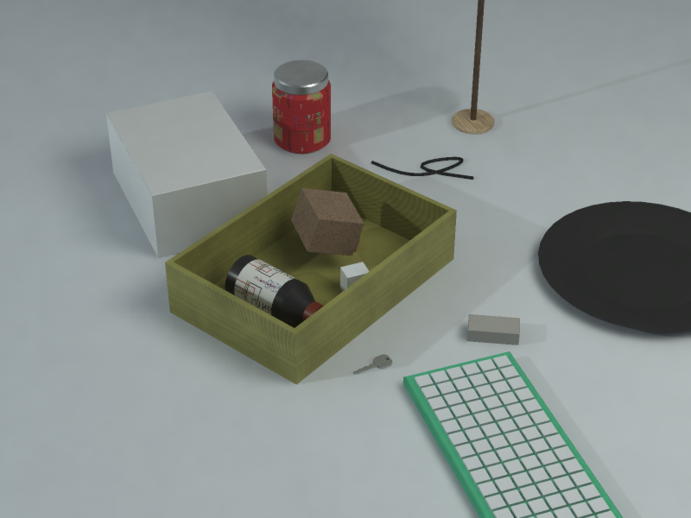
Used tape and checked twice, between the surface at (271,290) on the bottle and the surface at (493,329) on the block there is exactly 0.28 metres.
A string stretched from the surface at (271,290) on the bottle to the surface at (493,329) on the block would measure 0.28 metres.
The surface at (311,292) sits 1.71 metres from the camera.
